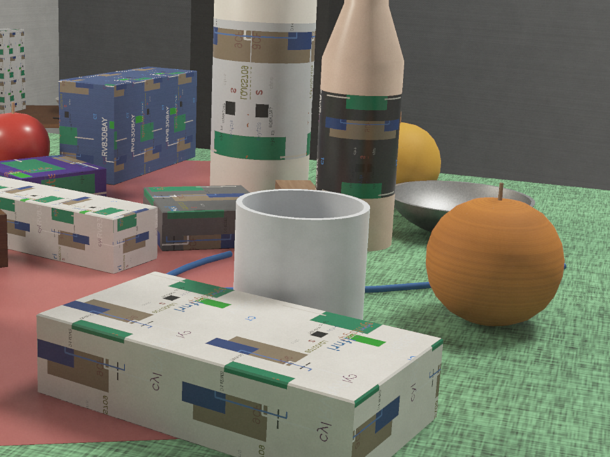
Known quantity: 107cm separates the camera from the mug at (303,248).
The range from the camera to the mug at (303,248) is 107cm.
